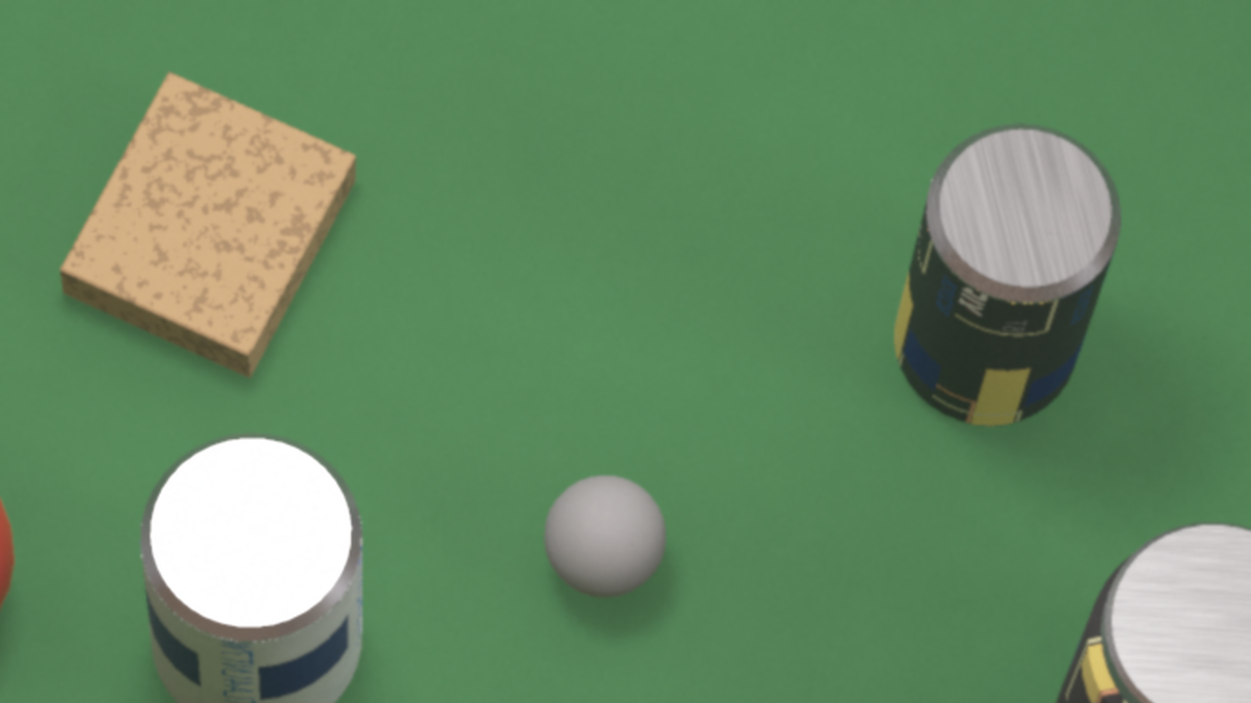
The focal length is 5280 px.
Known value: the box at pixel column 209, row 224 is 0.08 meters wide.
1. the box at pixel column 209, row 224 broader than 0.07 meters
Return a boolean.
true
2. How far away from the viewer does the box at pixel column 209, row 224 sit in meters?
1.92 meters
